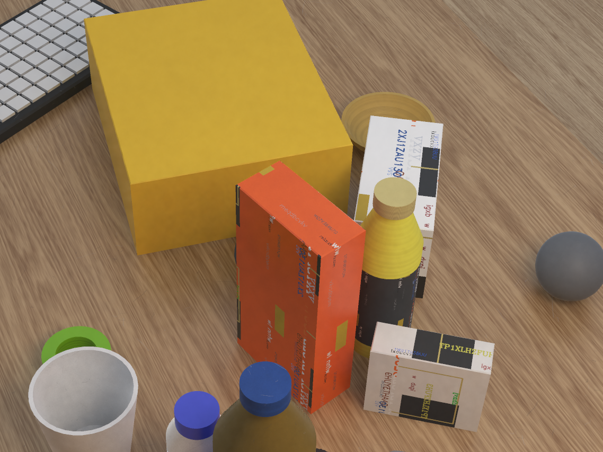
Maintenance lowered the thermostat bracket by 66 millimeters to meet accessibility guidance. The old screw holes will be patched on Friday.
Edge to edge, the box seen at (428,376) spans 85 millimeters.
